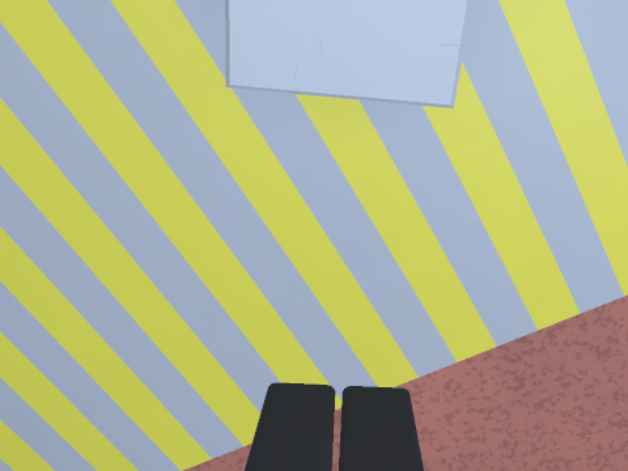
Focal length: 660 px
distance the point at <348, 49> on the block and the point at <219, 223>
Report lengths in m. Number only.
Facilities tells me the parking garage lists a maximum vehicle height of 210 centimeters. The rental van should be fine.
0.1
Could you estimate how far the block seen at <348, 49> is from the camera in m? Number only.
0.147
